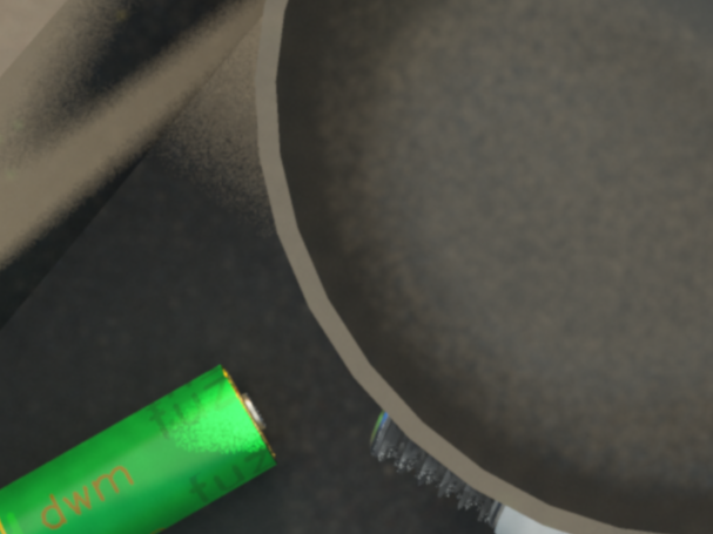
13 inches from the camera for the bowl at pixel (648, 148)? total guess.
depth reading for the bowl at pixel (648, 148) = 12 inches
